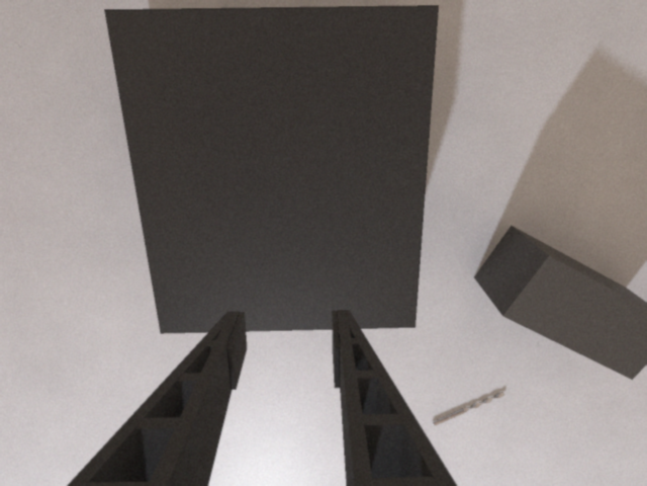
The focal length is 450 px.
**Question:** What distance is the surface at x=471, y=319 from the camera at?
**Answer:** Somewhere near 28.8cm.

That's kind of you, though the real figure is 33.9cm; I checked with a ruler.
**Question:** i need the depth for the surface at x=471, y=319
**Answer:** Using the given value, 33.9cm.

